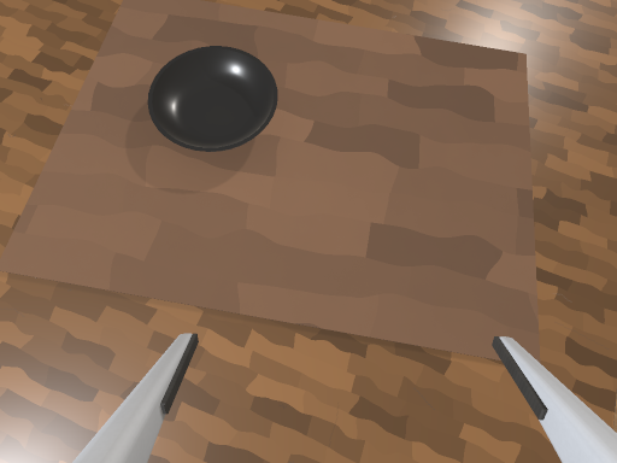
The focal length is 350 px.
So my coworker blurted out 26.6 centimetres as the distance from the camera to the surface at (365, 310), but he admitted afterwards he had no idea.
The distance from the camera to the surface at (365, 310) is 22.3 centimetres.
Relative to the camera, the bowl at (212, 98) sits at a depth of 26.6 centimetres.
